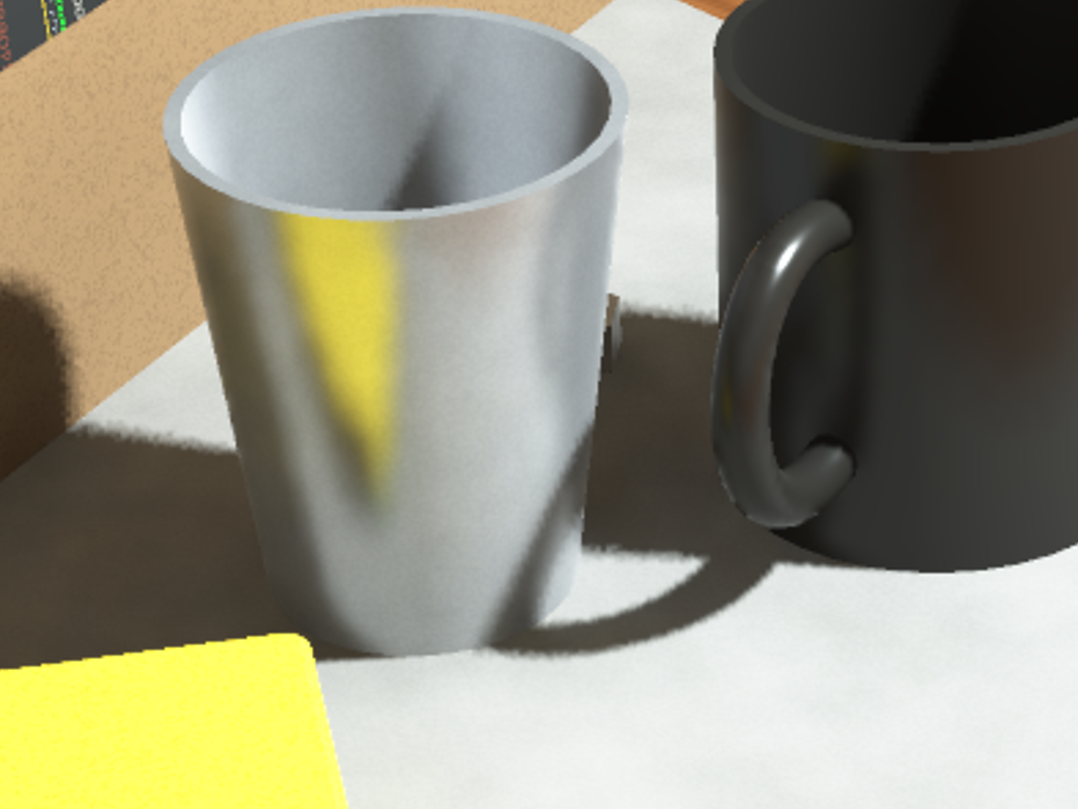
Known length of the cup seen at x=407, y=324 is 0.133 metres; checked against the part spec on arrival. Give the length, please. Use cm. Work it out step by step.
Actual size ≈ 13.3 cm, as given
There's nothing to calculate: the length is 13.3 cm.
